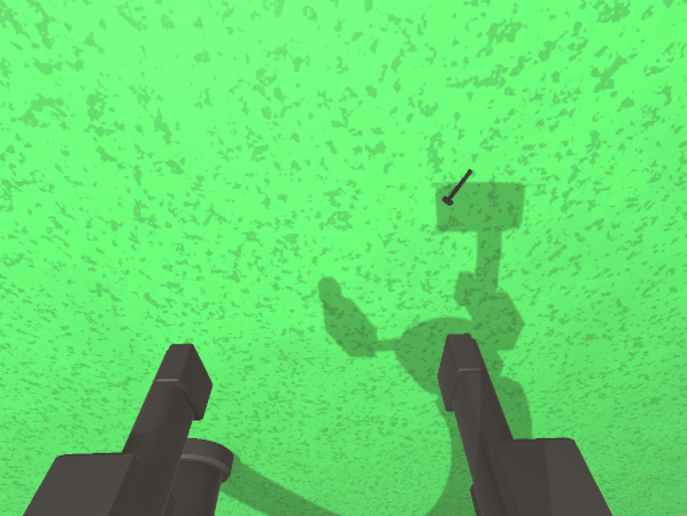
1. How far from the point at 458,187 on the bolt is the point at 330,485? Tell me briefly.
About 46.1 centimetres, straight-line.
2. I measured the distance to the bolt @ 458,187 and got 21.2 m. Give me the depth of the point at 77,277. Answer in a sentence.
It's roughly 24.7 centimetres from the lens.
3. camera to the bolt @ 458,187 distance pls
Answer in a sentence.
21.2 m can't be right. It looks like about 21.2 centimetres.
